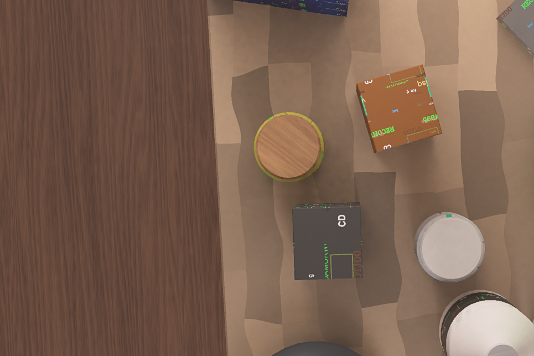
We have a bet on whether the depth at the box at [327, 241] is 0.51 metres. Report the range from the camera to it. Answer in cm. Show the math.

True span ≈ 6.5 cm
Opposite edges: (293, 242), (361, 239)
Apparent span = √((361 − 293)² + (242 − 239)²) = 68 px
Focal length ≈ 1930 px
Depth = focal length × true span ÷ apparent span = 1930 × 6.5 ÷ 68 = 184.5 cm
